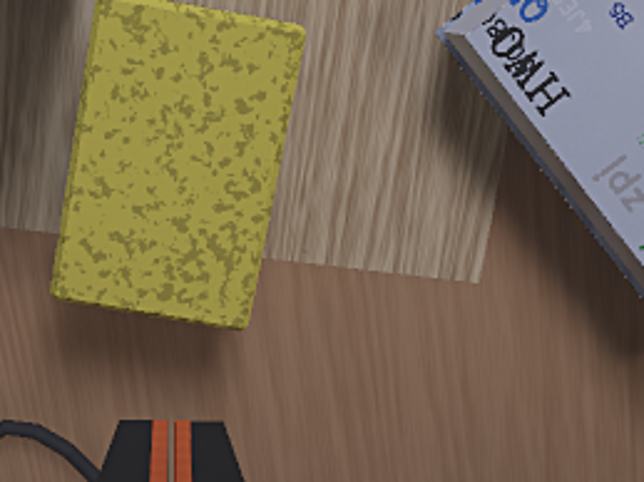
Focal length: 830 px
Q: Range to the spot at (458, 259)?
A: 11.1 inches
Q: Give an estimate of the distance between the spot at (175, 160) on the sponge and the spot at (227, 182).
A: 0.6 inches
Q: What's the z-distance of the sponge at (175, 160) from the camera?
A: 8.6 inches
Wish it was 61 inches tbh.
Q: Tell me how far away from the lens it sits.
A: 8.6 inches
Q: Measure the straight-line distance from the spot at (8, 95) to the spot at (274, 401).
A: 5.2 inches
